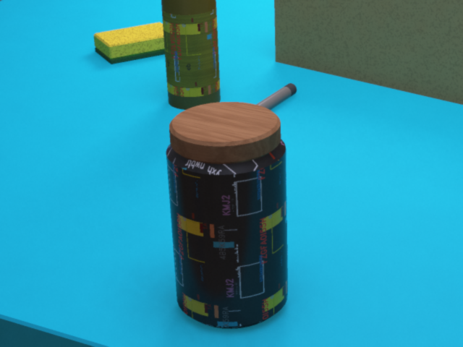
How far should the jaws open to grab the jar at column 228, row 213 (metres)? Roughly 0.077 meters
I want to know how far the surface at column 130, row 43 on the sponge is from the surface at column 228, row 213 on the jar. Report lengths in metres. Roughly 0.602 meters
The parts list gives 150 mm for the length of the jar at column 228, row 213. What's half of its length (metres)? 0.075 meters
